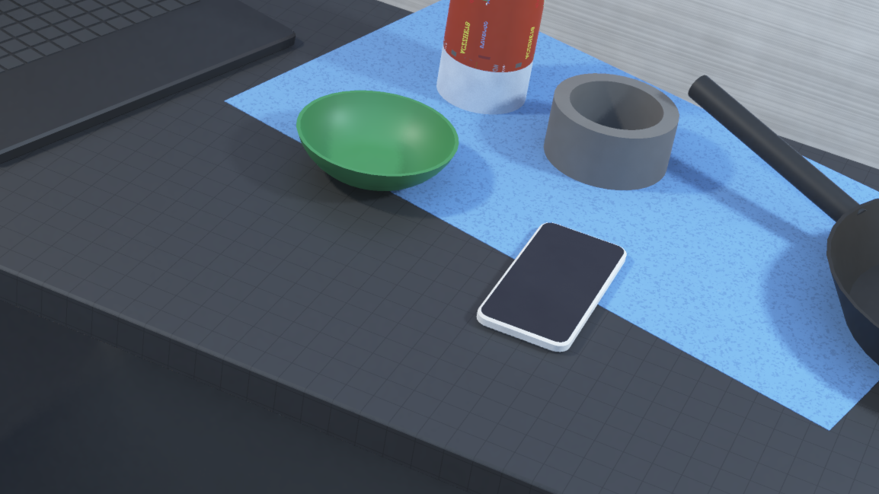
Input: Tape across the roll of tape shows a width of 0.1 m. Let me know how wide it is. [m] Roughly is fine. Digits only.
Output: 0.1
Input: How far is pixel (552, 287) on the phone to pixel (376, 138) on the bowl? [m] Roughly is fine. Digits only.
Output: 0.2
